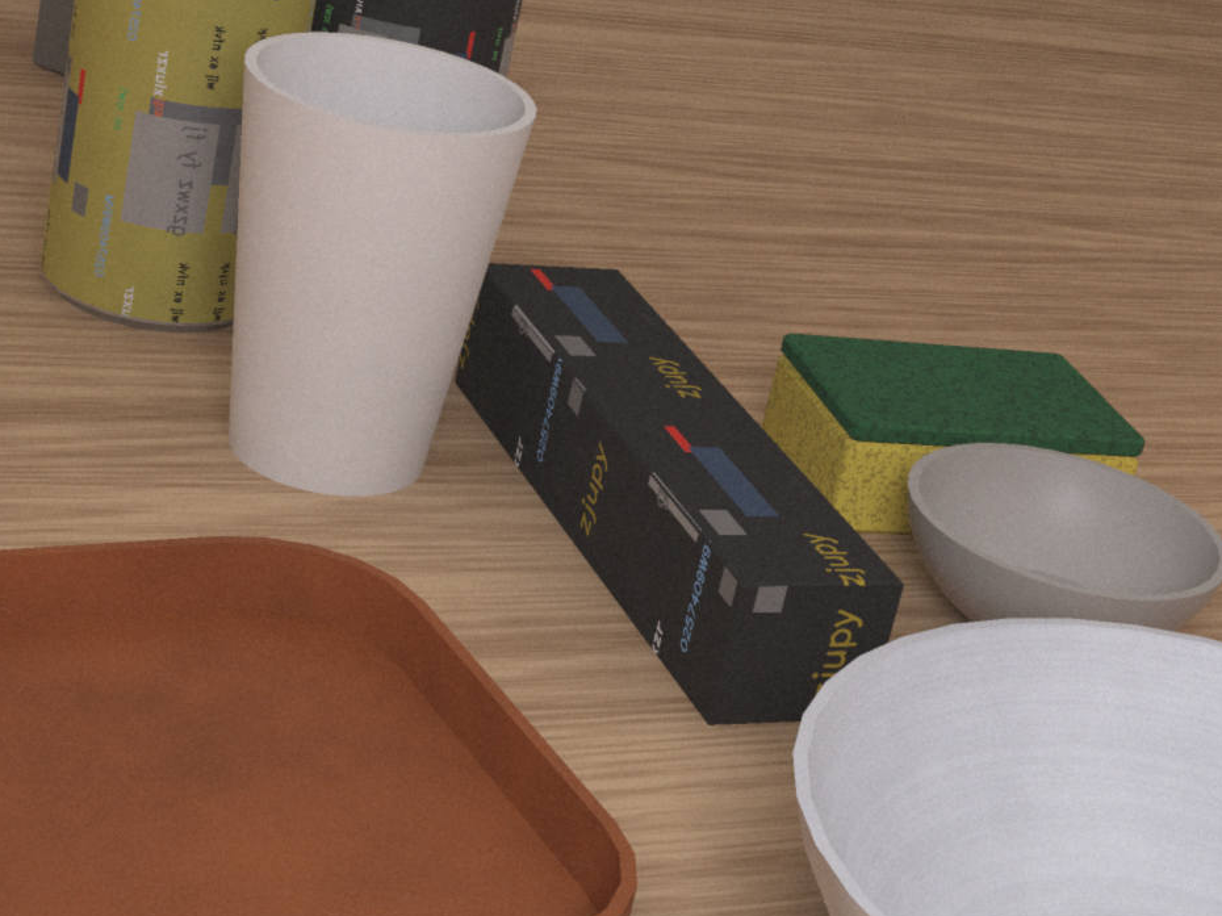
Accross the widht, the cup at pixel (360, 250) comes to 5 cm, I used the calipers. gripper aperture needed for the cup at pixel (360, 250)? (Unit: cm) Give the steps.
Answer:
Physical span ≈ 5.0 cm (from the question)
Answer: 5.0 cm
